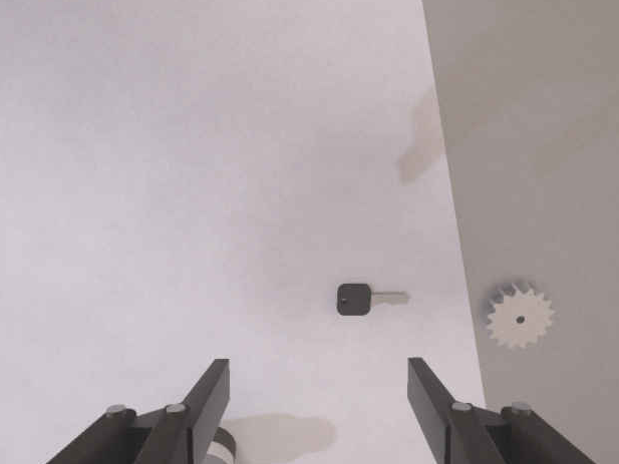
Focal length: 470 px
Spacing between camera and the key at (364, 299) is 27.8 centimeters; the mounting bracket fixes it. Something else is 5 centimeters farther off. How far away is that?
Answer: 32.8 centimeters.
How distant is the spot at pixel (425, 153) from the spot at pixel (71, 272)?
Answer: Approx. 20.7 centimeters.
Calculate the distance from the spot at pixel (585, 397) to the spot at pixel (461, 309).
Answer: Approx. 12.1 centimeters.
